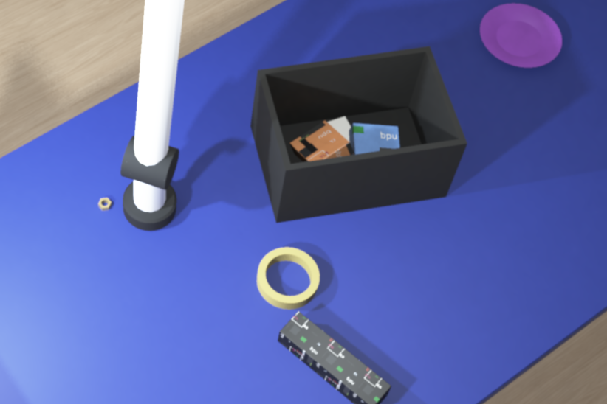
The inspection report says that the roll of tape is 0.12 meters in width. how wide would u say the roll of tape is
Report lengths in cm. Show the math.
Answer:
True size = 12.0 cm, as given
No estimate is needed, so the answer is 12.0 cm.
